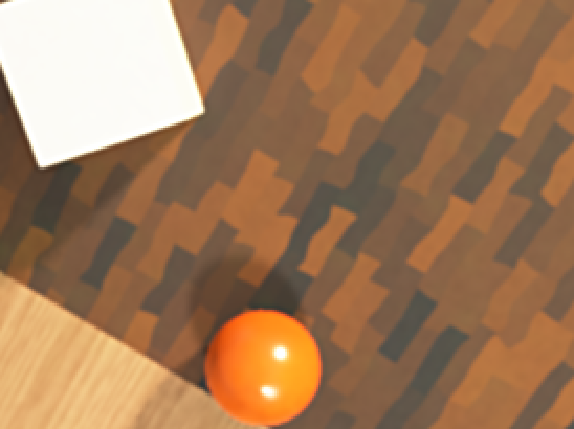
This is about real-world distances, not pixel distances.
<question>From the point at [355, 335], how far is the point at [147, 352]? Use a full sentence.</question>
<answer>As the crow flies, the point at [355, 335] to the point at [147, 352] is 8.3 centimeters.</answer>
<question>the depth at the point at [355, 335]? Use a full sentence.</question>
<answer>Relative to the camera, the point at [355, 335] sits at a depth of 35.6 centimeters.</answer>
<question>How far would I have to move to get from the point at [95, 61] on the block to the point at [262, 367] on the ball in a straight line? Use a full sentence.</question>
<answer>The straight-line distance between the point at [95, 61] on the block and the point at [262, 367] on the ball is 11.7 centimeters.</answer>
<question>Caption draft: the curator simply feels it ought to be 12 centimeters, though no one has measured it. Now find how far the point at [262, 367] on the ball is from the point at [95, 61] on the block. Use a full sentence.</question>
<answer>The distance from the point at [95, 61] on the block to the point at [262, 367] on the ball is 11.7 centimeters.</answer>
